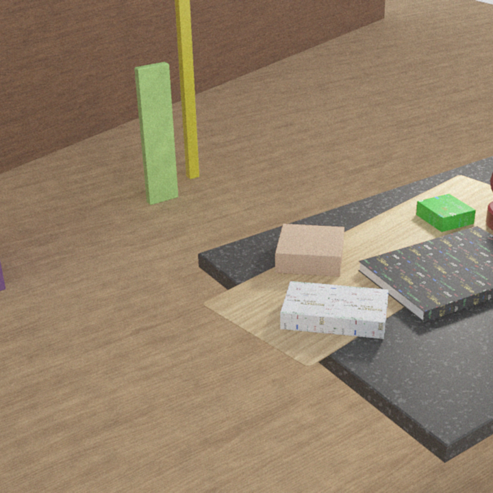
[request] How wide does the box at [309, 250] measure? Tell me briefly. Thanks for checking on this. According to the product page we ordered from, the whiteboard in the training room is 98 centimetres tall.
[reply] About 10 centimetres across.
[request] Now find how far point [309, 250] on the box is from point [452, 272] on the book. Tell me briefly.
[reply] I'd say 22 centimetres.
